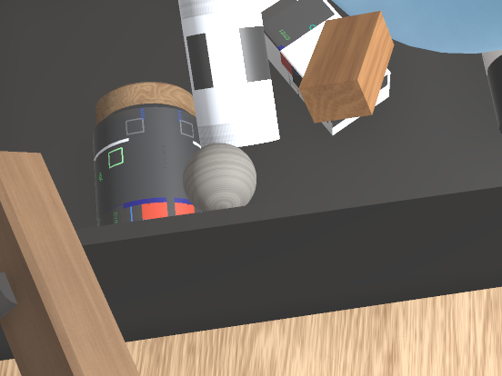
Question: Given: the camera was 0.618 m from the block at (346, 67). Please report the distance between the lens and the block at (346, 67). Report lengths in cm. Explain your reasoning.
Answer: Depth = 61.8 cm, as given
So the depth is 61.8 cm.
